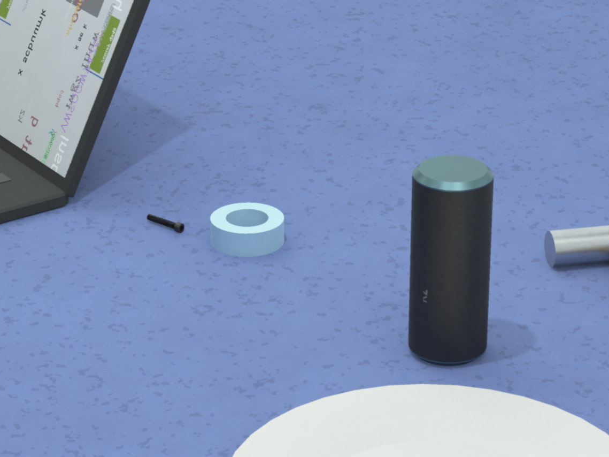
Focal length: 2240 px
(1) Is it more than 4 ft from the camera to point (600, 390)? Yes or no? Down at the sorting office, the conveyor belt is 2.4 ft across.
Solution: Yes
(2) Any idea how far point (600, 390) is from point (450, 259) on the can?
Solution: 0.4 ft
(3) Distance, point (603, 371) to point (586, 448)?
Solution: 0.4 ft
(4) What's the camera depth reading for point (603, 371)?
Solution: 4.9 ft
